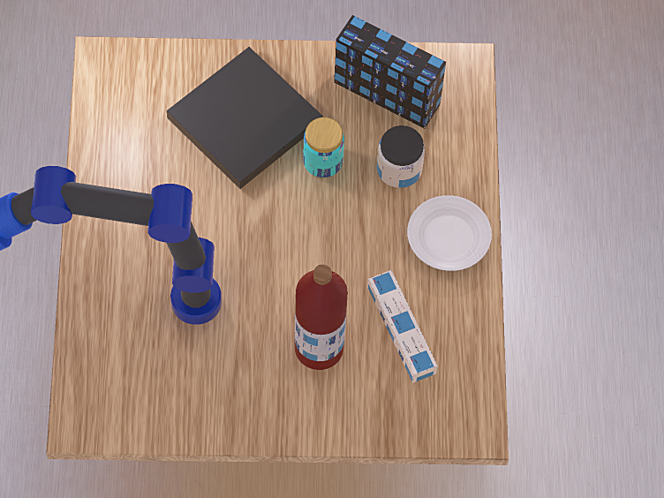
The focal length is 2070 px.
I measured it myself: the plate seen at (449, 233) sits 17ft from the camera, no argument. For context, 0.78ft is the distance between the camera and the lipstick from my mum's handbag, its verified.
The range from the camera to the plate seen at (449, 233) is 17ft.
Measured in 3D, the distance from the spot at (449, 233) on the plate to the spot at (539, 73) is 4.5ft.
